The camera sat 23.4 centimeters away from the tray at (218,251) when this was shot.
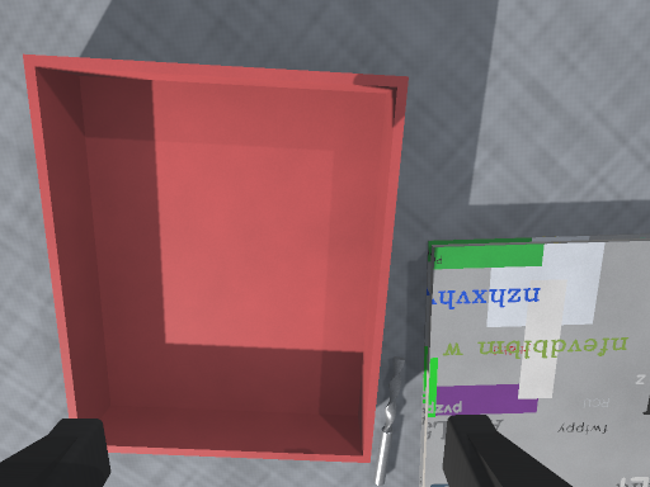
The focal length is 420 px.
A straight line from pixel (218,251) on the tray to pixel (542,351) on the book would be 19.3 centimeters long.
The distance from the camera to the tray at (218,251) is 23.4 centimeters.
